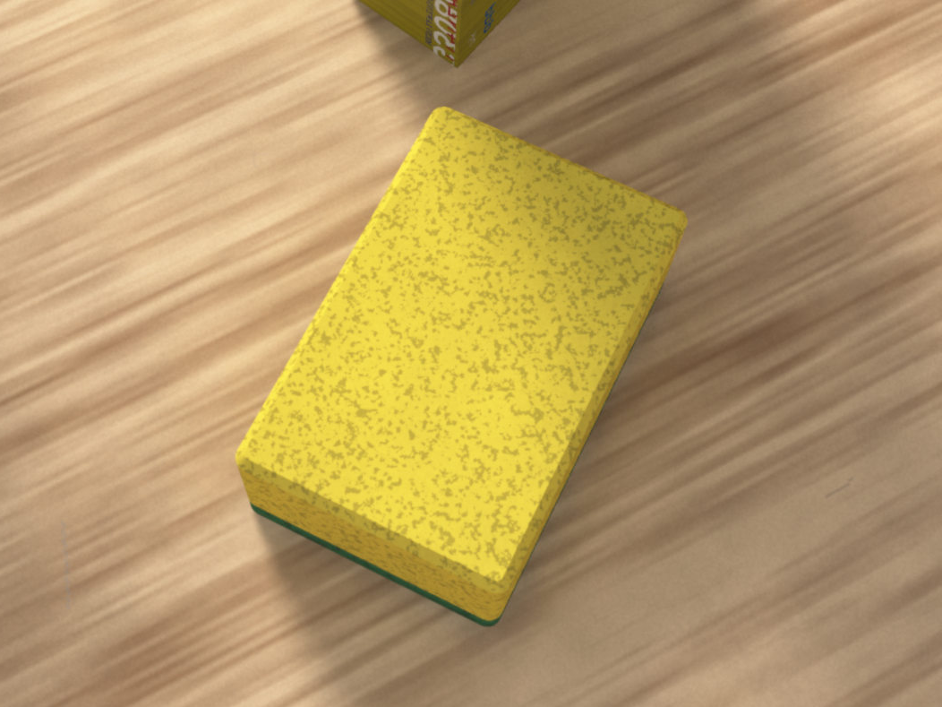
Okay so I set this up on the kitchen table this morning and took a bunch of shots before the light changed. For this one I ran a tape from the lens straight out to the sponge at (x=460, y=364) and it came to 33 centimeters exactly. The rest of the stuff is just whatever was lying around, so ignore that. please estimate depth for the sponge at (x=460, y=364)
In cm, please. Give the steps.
Depth = 33.0 cm, as given
So the depth is 33.0 cm.
